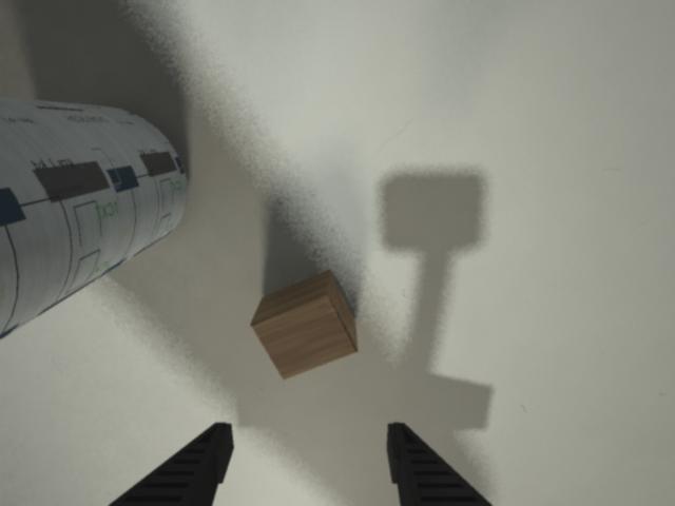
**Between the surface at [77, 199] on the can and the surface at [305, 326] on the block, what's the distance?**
10.1 centimetres

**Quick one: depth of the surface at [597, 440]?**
22.8 centimetres

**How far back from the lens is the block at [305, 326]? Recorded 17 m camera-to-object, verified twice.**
I think there's been a mix-up: it looks like 16.8 centimetres, not 17 m.

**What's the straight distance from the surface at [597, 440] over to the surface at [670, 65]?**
21.3 centimetres

